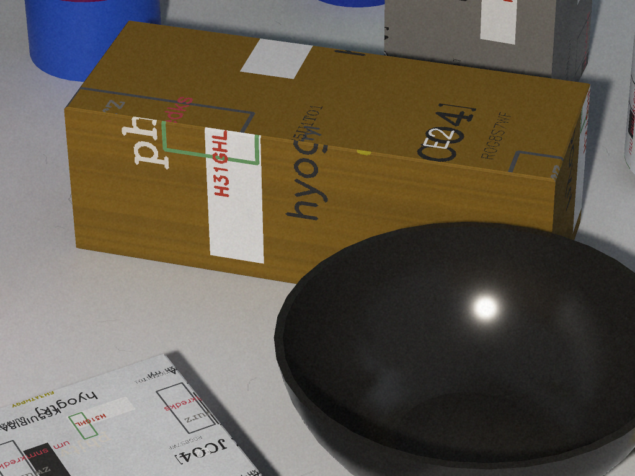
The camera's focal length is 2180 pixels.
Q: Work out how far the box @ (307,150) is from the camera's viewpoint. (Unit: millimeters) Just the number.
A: 802
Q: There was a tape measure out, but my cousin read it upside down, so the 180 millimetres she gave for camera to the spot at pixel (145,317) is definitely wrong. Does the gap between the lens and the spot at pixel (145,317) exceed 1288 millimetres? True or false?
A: False.
